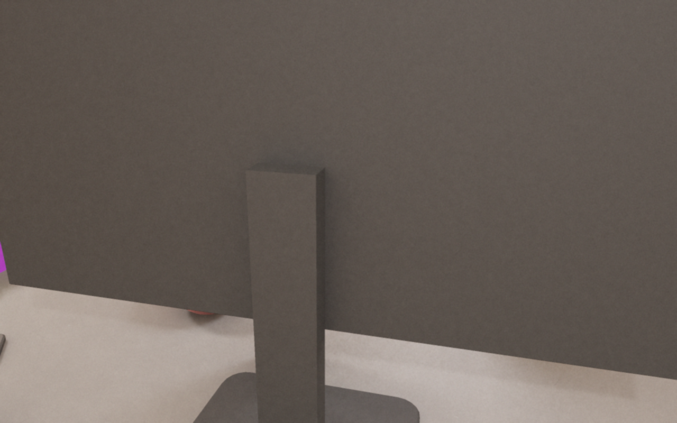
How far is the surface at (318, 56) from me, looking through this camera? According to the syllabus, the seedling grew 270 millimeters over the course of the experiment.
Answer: 372 millimeters
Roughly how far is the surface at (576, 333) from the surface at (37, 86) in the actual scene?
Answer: 483 millimeters
